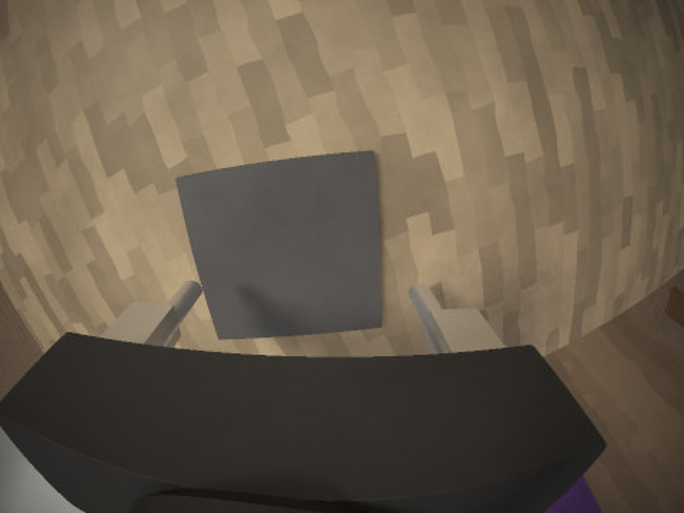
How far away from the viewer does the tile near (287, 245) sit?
17.4 centimeters
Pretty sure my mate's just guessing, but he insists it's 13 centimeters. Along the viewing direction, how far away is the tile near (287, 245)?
17.4 centimeters
